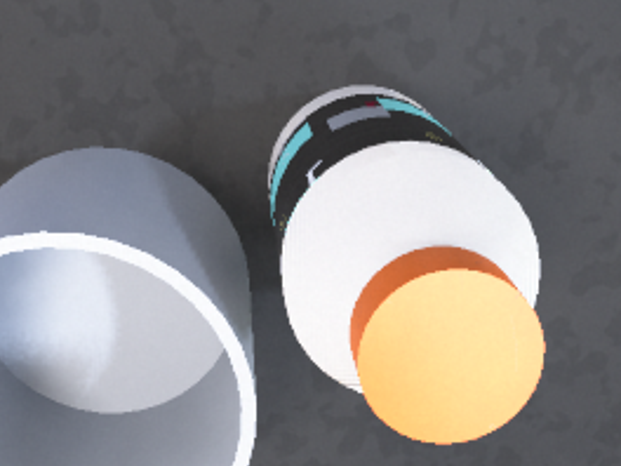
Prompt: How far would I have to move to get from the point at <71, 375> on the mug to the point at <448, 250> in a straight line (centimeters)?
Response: approximately 15.6 cm

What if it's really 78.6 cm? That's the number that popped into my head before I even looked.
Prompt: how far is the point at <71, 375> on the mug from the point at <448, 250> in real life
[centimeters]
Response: approximately 15.6 cm

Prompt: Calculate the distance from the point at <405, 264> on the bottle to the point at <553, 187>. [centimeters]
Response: approximately 13.5 cm

